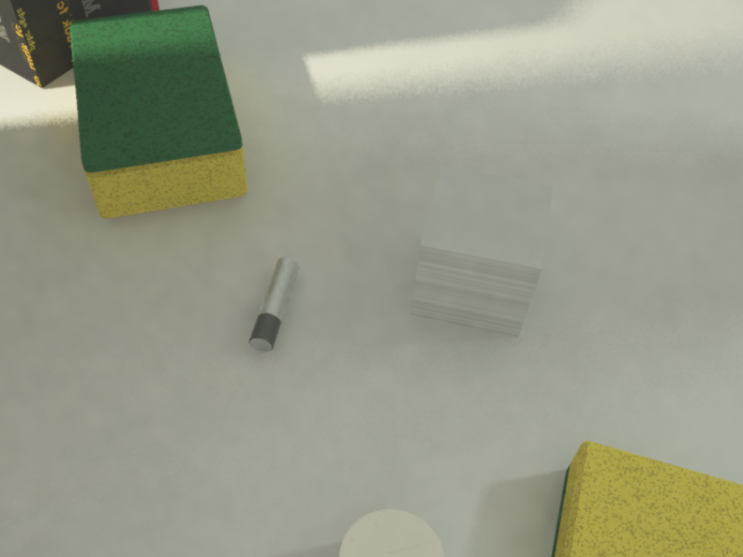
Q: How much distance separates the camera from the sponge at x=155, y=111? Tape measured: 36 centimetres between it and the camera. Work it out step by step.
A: Depth = 36.0 cm (given)
No estimate is needed, so the answer is 36.0 cm.
